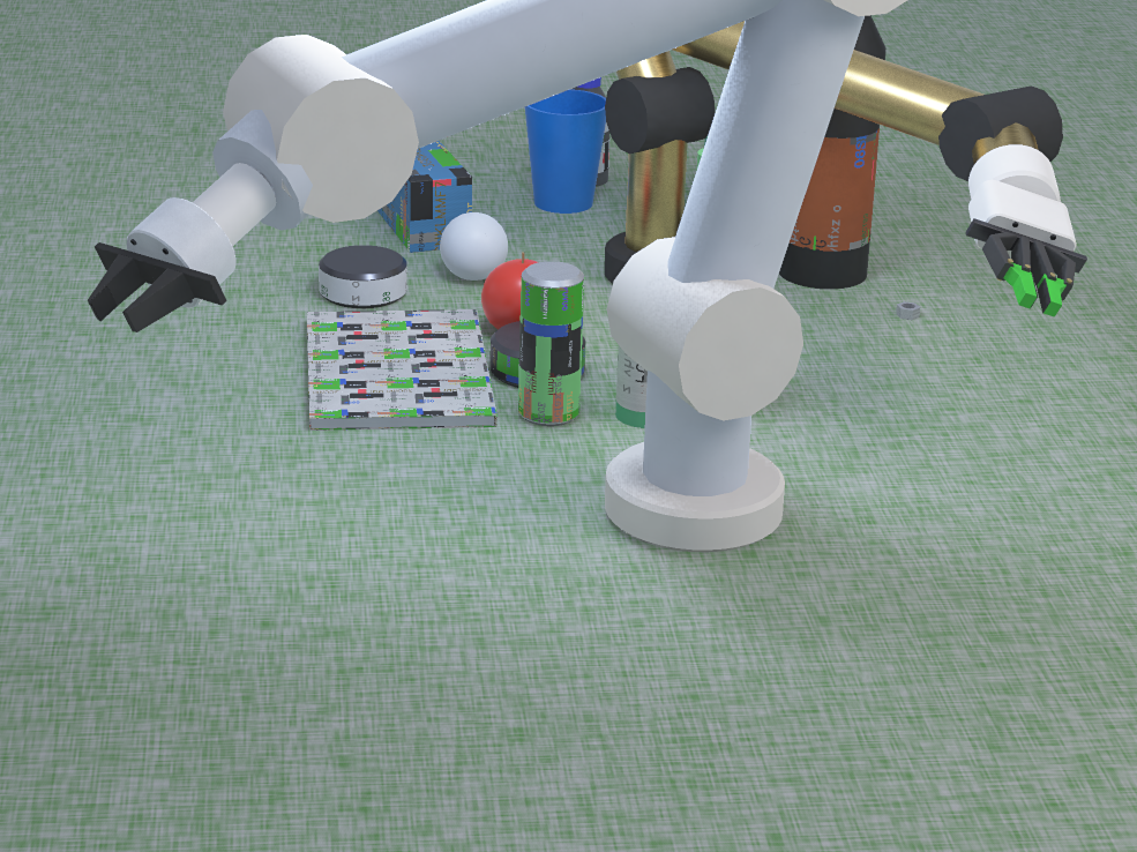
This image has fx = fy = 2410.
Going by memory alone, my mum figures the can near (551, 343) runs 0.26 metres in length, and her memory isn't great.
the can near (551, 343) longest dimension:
0.14 metres
